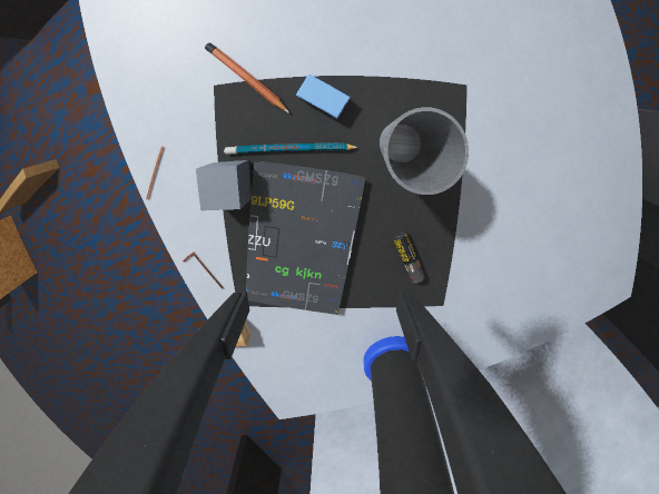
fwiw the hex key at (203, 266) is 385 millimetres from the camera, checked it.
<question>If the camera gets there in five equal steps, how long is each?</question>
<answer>77 millimetres</answer>
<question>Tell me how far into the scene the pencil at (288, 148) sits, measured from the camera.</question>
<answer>320 millimetres</answer>
